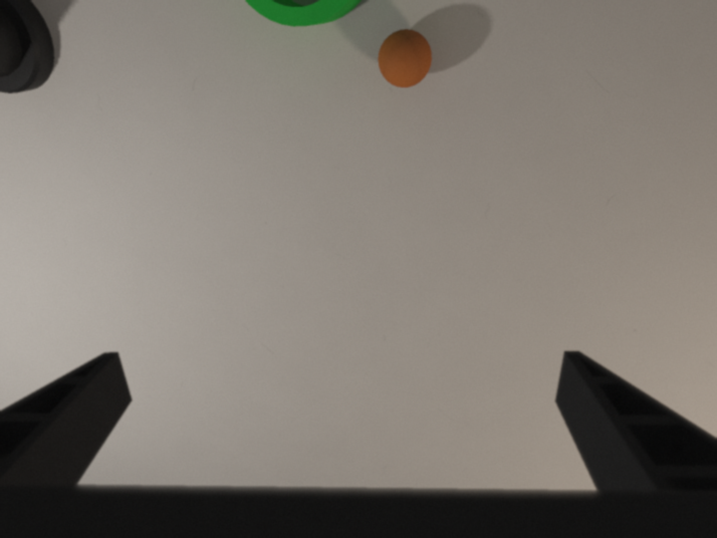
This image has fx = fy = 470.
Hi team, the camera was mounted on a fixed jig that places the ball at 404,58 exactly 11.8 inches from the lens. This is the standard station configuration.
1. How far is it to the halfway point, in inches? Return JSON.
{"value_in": 5.9}
